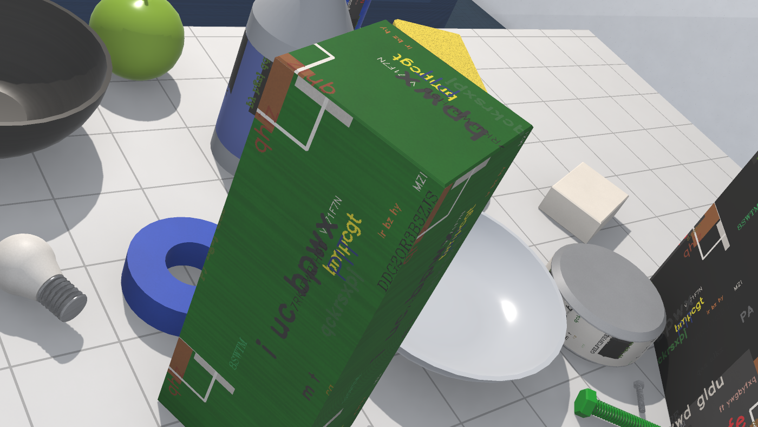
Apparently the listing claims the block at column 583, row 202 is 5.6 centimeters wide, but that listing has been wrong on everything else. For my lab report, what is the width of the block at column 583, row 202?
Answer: I'd put it at 4.8 centimeters.
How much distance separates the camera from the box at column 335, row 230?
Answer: The depth is 29.1 centimeters.
